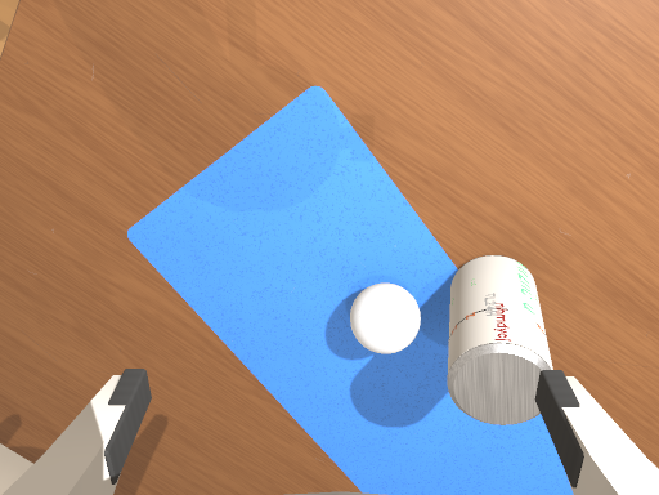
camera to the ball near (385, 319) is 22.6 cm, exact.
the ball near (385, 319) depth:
22.6 cm
